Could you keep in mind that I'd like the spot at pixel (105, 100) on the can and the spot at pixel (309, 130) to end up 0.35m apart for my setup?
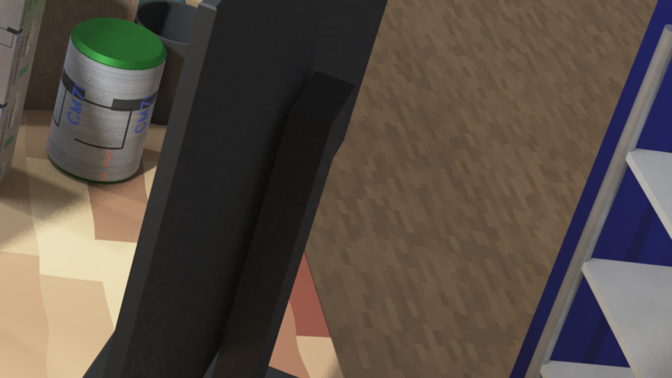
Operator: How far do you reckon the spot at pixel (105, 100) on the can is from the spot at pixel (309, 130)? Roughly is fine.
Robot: Somewhere around 0.39m.
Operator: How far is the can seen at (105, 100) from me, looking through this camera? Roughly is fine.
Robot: 1.45m.
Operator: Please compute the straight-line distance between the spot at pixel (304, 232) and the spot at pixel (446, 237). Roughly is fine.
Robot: About 2.28m apart.
